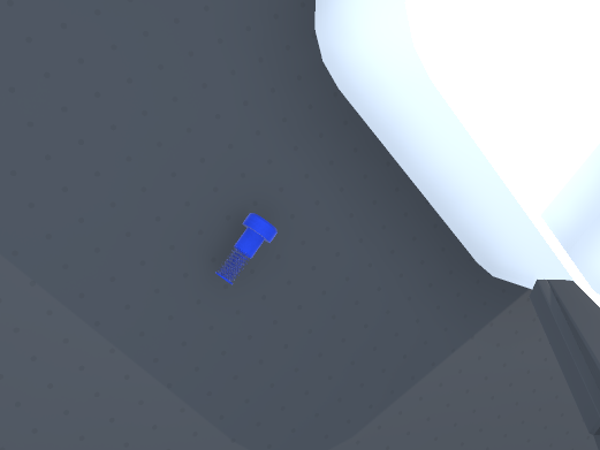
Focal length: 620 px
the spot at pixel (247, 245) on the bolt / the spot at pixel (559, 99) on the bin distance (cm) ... 16.1
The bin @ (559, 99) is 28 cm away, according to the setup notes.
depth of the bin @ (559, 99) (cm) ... 28
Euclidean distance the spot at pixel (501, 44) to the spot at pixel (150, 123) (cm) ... 14.9
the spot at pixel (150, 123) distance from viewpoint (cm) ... 20.7
